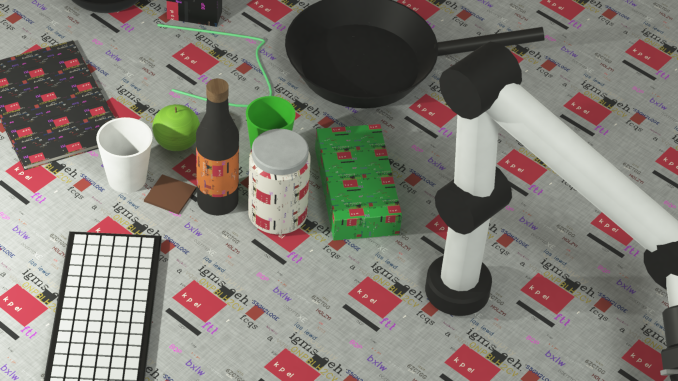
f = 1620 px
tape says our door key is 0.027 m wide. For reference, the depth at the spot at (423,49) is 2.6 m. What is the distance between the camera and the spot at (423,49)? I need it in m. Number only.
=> 2.6
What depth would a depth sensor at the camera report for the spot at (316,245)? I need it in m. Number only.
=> 2.34
